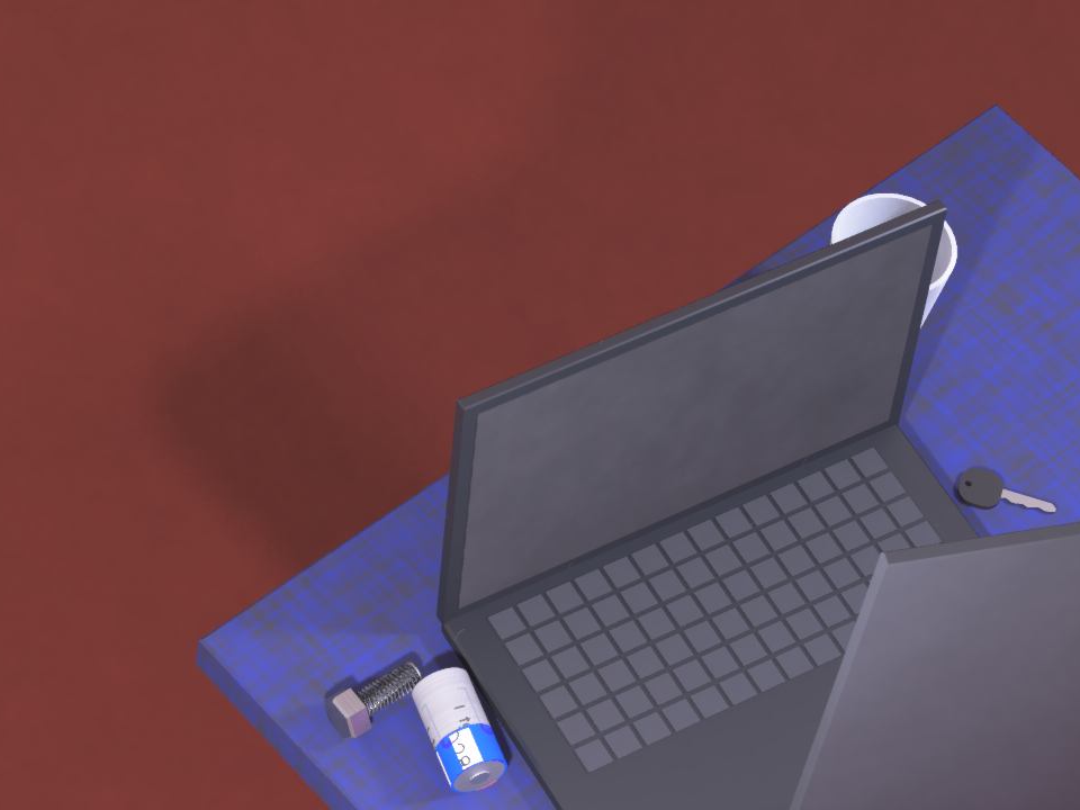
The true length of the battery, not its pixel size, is 0.2 feet.
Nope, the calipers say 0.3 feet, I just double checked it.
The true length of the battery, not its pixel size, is 0.3 feet.
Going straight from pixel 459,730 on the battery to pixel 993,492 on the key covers 1.7 feet.
